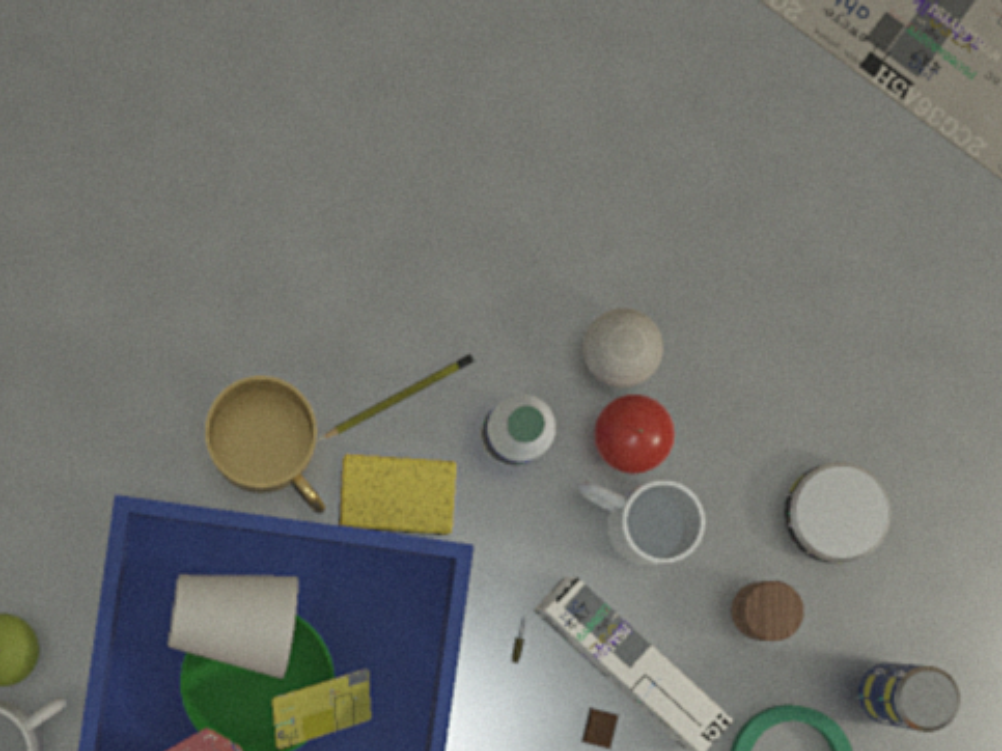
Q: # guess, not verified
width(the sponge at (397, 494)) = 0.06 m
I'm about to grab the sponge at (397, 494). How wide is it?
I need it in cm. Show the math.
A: Distance from the camera ≈ 212.8 cm
Edge pixels: (395, 529), (400, 457)
Apparent size = sqrt((400 - 395)^2 + (529 - 457)^2) = 72 px
Focal length ≈ 2530 px
Actual size = distance from the camera * apparent size / focal length = 212.8 * 72 / 2530 = 6.1 cm
